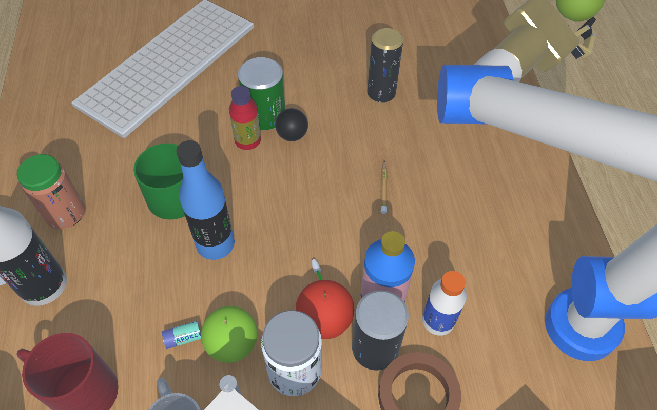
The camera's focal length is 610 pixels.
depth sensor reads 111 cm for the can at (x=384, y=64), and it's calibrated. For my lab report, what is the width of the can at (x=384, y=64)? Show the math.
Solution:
Depth = 111.0 cm (as stated)
Endpoints: (369, 63), (399, 66)
Apparent size = √((399 - 369)² + (66 - 63)²) = 30 px
Actual size = depth × apparent size / focal length = 111.0 × 30 / 610 = 5.5 cm
